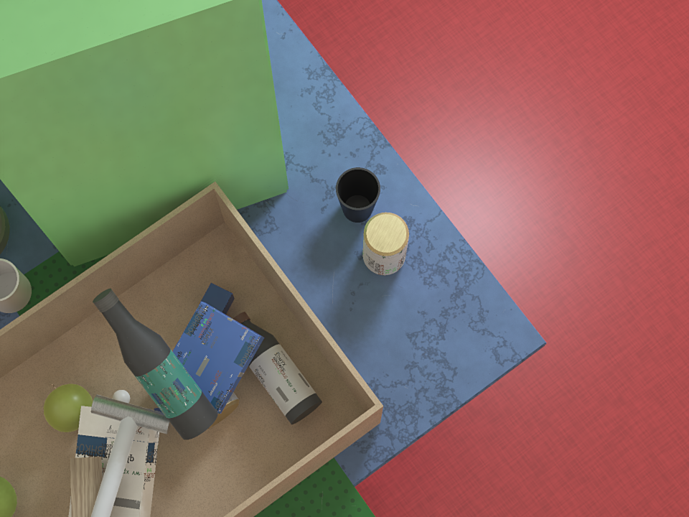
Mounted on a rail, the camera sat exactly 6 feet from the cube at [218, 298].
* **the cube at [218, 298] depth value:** 6 feet
